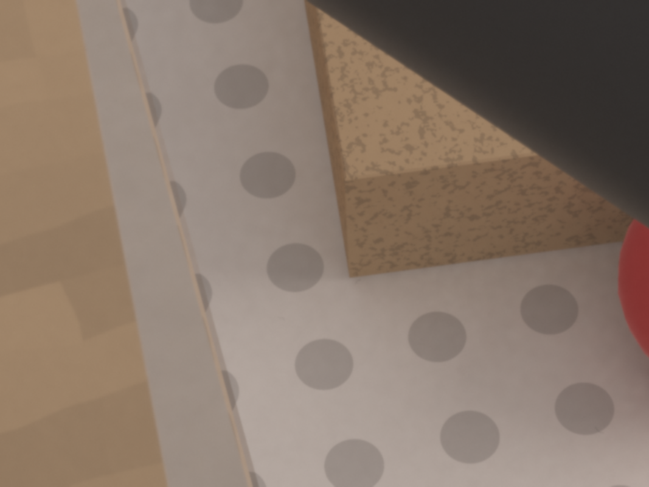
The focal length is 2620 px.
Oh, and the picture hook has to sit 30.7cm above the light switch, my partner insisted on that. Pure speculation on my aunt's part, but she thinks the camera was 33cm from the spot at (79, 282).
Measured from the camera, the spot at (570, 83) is 34.7cm away.
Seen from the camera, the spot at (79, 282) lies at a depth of 196.9cm.
